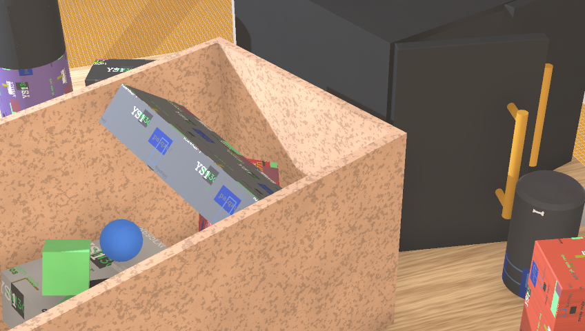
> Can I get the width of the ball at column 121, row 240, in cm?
3.8 centimetres
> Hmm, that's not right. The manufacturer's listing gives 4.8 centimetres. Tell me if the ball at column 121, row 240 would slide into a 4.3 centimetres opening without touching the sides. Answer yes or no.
no
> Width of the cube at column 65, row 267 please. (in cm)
4.9 centimetres
